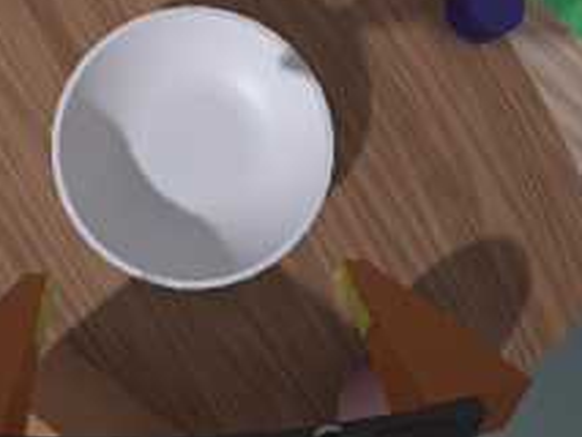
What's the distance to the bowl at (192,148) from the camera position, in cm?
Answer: 24.2 centimetres.
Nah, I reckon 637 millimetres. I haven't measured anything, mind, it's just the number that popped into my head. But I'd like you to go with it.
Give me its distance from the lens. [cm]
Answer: 24.2 centimetres.
